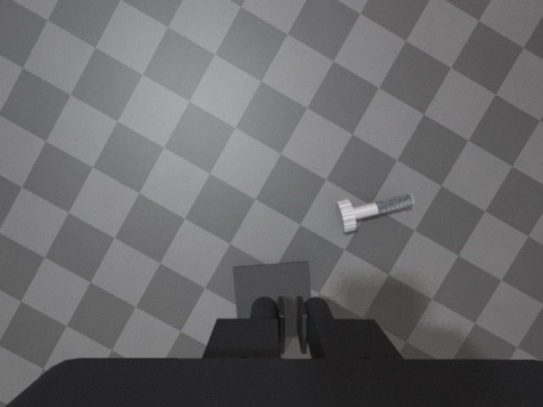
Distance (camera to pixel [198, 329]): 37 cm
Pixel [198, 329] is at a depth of 37 cm.
